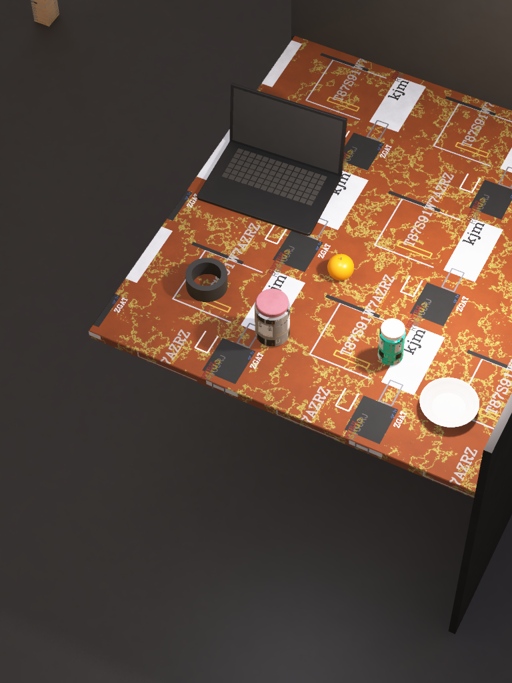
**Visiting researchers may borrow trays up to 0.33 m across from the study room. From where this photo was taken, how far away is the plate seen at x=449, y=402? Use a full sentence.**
Measured from the camera, the plate seen at x=449, y=402 is 3.89 m away.

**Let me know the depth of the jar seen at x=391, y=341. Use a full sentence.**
The depth at the jar seen at x=391, y=341 is 3.88 m.

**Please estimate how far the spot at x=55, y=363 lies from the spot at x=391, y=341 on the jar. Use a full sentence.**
Between the spot at x=391, y=341 on the jar and the spot at x=55, y=363, the distance is 1.37 m.

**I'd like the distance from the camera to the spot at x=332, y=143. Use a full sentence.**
The z-distance from the camera to the spot at x=332, y=143 is 4.24 m.

